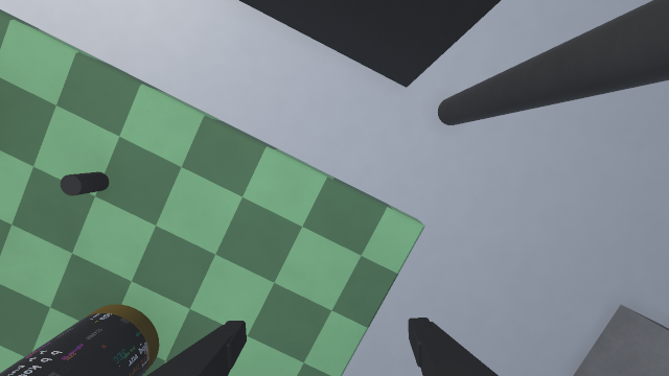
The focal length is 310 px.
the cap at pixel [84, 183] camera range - 23.2 centimeters
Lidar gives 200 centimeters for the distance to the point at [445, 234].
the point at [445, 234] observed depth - 200 centimeters
